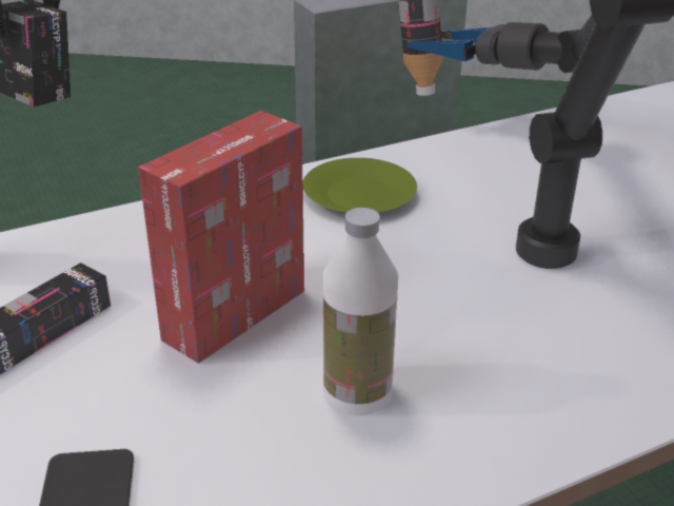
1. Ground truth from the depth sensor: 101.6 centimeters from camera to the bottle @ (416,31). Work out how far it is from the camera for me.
101.6 centimeters
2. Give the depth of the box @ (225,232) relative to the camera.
64.9 centimeters
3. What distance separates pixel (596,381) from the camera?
66.8 centimeters
